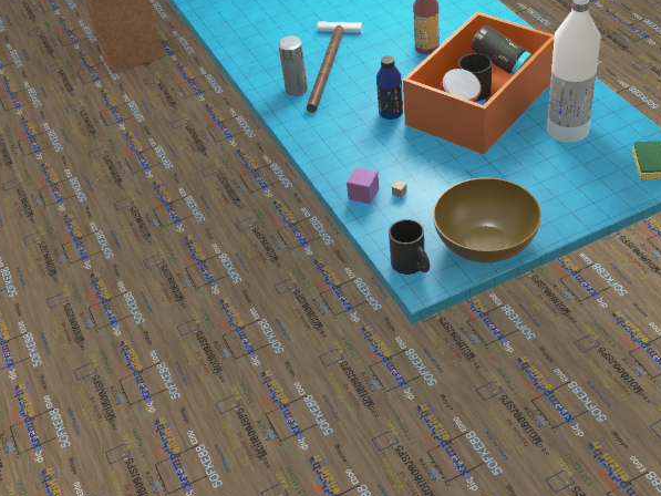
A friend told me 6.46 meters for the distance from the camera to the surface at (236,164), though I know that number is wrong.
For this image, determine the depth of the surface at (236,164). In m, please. About 3.5 meters.
